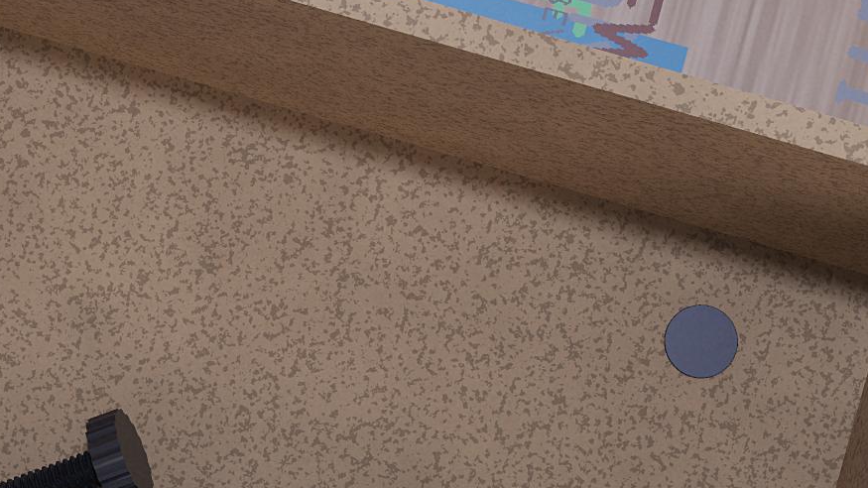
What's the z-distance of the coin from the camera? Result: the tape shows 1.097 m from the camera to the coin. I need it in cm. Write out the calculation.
Depth: about 109.7 cm (your figure)
No estimate is needed, so the answer is 109.7 cm.
